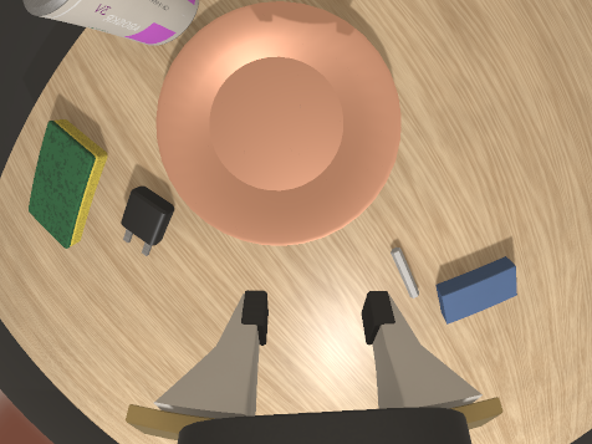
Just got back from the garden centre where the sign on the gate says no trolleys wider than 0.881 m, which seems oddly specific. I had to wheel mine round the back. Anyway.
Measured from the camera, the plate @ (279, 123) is 0.209 m away.
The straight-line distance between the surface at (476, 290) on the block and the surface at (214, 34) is 0.28 m.
